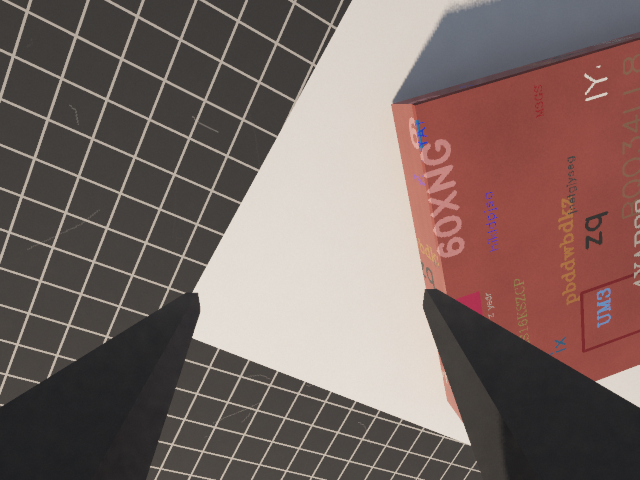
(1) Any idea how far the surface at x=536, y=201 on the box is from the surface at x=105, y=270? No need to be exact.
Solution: 18 centimetres.
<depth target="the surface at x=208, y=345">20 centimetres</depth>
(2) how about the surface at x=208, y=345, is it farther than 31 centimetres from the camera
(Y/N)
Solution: N.
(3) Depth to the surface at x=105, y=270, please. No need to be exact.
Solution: 18 centimetres.
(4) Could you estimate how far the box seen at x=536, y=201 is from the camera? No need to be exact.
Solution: 18 centimetres.
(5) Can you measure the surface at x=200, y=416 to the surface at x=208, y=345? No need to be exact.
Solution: 4 centimetres.
